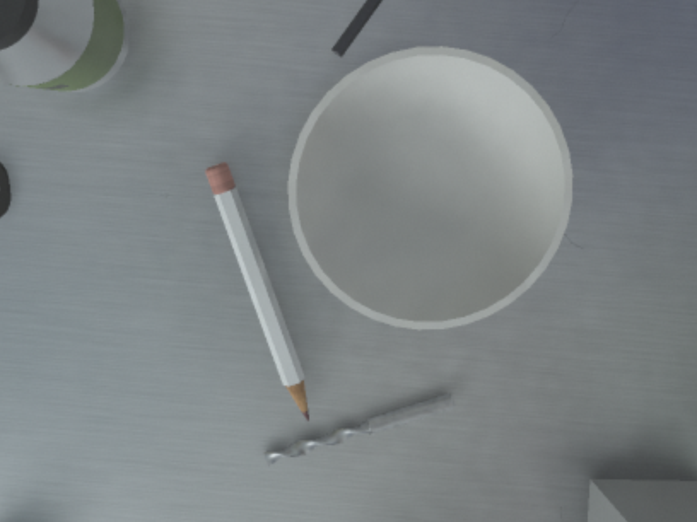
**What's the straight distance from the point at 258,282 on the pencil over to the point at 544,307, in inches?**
4.6 inches

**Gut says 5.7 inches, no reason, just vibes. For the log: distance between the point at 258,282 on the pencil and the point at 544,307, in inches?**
4.6 inches

